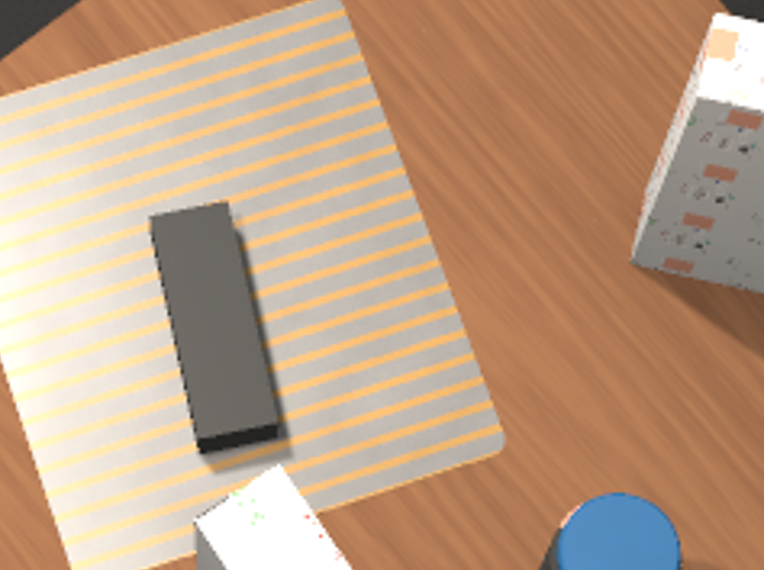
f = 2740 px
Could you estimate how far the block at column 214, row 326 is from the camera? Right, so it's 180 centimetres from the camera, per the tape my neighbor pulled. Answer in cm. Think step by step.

Depth ≈ 180.0 cm (as stated)
No estimate is needed, so the answer is 180.0 cm.
